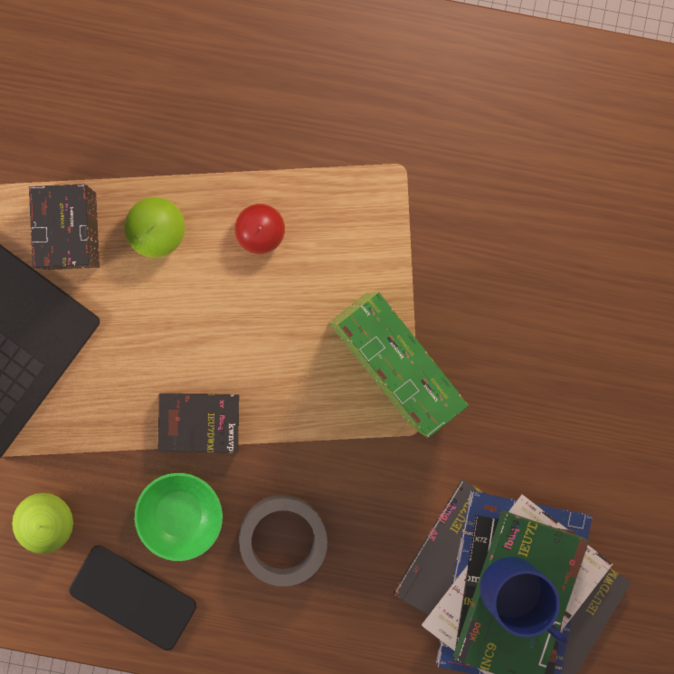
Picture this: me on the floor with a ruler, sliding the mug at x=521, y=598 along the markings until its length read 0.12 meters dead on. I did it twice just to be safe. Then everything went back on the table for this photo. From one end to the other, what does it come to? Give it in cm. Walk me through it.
Real size = 12.0 cm (from the question)
So the length is 12.0 cm.
